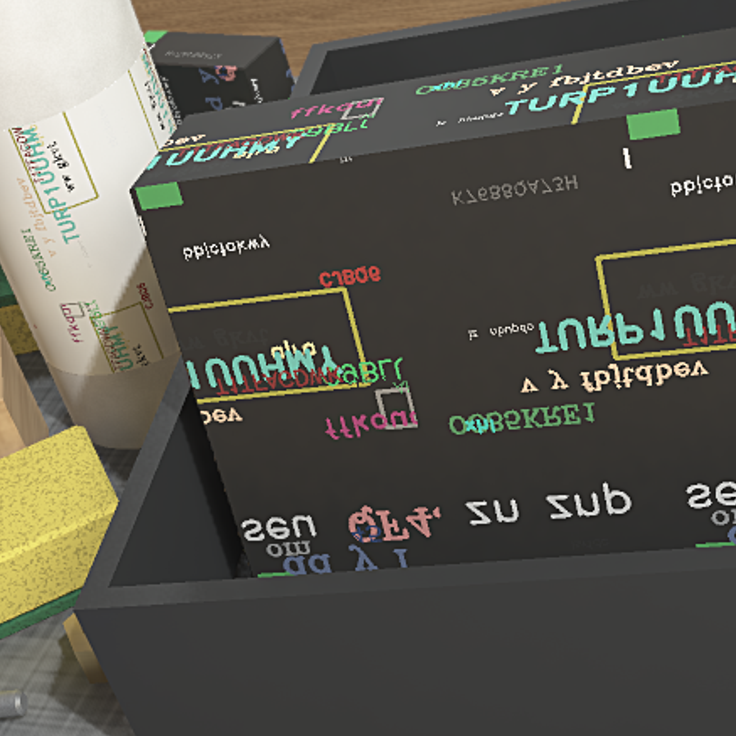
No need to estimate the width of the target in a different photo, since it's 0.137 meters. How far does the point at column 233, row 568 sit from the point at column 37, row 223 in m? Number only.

0.155

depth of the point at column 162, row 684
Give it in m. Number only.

0.593

